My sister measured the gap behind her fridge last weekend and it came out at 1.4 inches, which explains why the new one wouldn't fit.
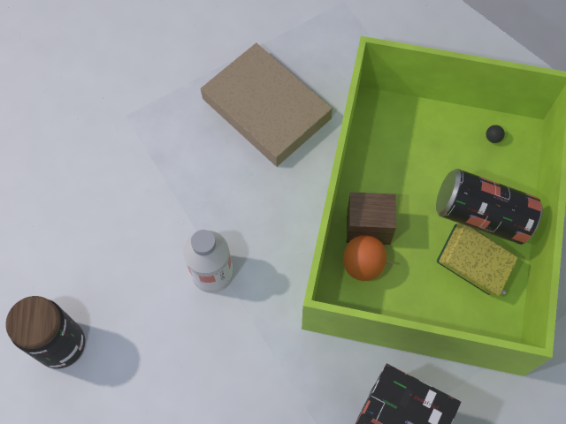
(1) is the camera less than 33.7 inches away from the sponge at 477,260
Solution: No.
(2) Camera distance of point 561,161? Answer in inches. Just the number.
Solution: 39.8
